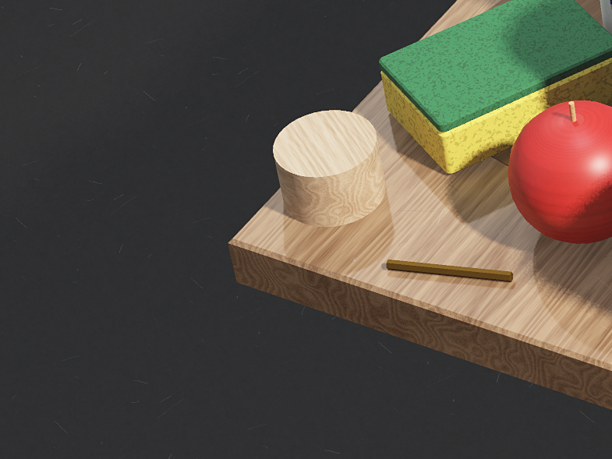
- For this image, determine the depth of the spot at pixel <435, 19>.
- Around 2.81 metres.
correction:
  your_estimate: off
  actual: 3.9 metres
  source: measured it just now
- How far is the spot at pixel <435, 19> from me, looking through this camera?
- 3.9 metres.
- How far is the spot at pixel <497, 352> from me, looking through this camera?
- Around 2.16 metres.
